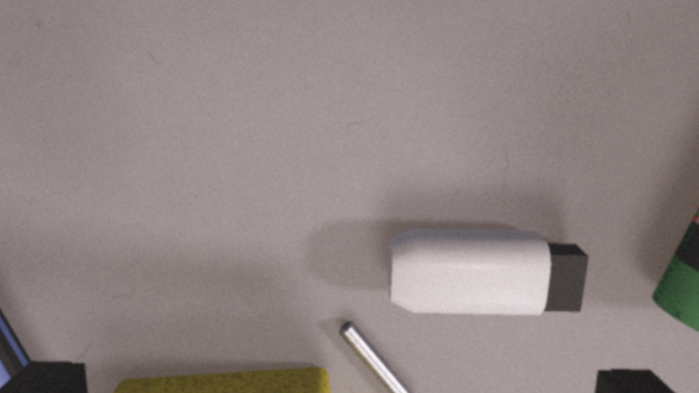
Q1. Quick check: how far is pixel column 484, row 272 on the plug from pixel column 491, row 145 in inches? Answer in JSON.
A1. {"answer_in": 1.3}

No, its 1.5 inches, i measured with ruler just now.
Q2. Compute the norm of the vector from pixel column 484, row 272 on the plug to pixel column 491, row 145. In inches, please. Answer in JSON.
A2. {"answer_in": 1.5}

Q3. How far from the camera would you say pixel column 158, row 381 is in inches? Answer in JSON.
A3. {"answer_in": 7.6}

